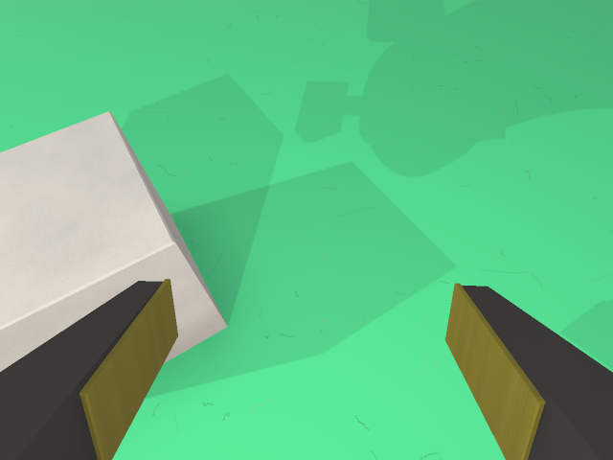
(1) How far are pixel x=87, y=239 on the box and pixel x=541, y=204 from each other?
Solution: About 10 inches
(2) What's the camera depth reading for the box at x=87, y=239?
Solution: About 6 inches
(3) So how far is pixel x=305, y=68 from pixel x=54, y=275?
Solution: About 12 inches
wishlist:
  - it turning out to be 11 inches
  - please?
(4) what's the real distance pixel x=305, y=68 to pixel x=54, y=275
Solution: About 12 inches
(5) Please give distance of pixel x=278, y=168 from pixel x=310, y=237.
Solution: About 3 inches
